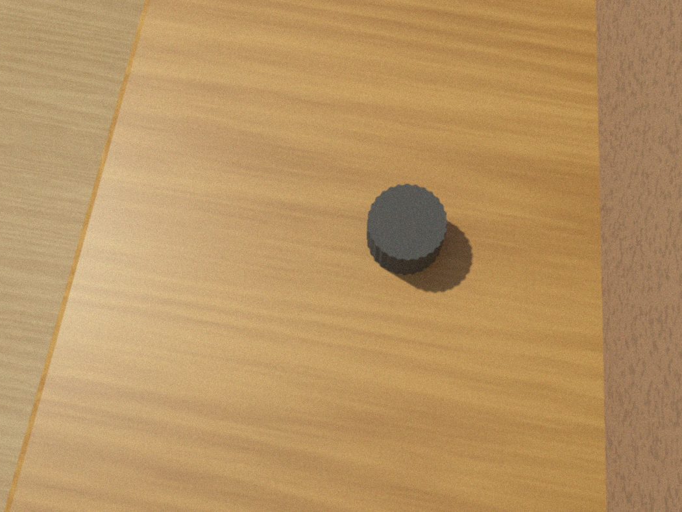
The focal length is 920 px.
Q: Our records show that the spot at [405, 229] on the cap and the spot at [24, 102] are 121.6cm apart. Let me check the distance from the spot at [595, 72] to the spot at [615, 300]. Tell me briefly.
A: I get 8.1cm.
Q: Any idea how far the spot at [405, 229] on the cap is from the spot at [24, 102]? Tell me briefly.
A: It's 121.6cm.
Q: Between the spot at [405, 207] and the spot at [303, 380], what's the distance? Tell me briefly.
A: It comes to 5.9cm.
